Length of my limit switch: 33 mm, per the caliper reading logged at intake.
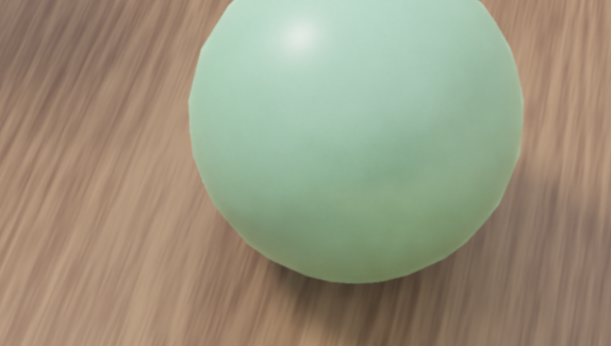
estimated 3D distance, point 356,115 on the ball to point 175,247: 70 mm
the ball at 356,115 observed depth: 365 mm
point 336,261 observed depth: 381 mm
